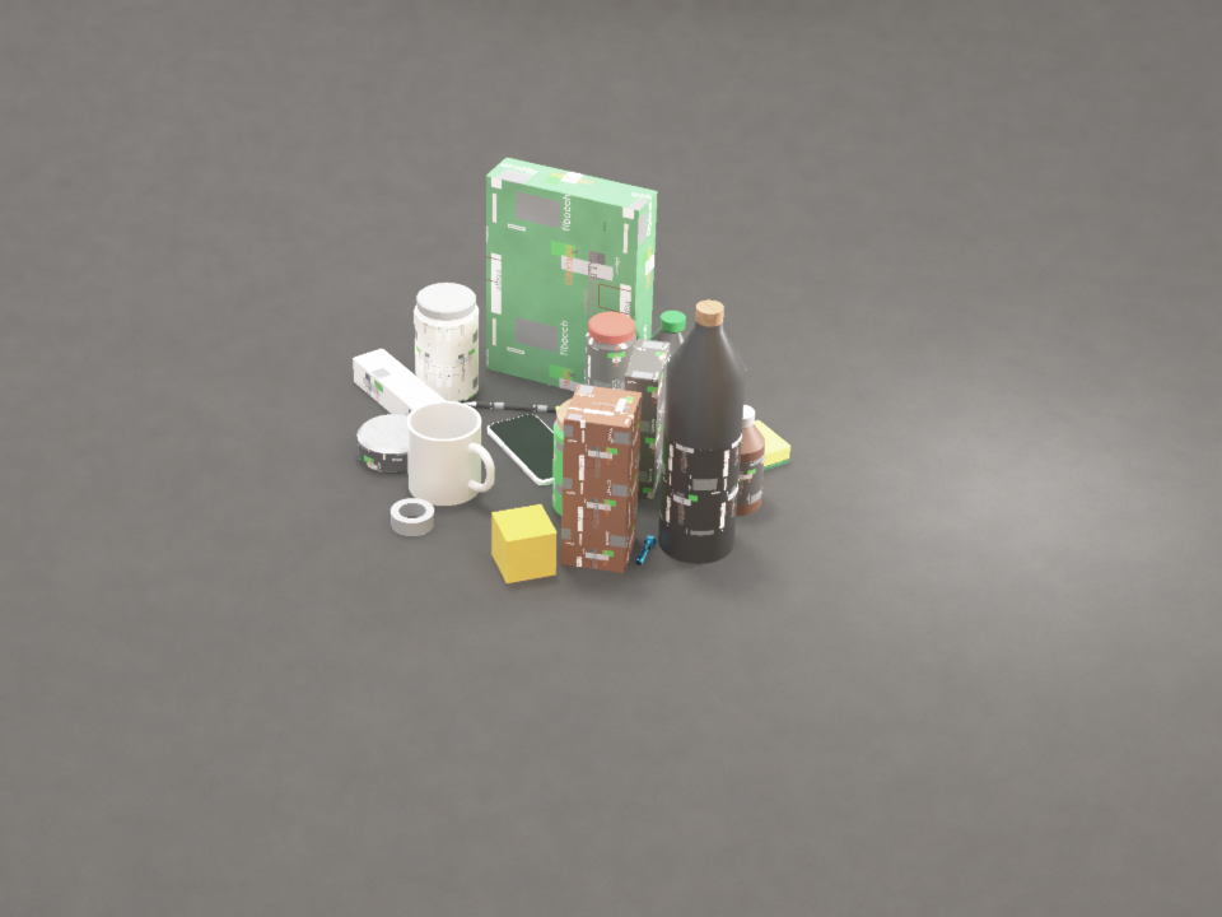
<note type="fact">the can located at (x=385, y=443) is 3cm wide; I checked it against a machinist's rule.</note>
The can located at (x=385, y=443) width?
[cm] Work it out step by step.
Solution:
Physical size ≈ 3.0 cm, as given
So the width is 3.0 cm.
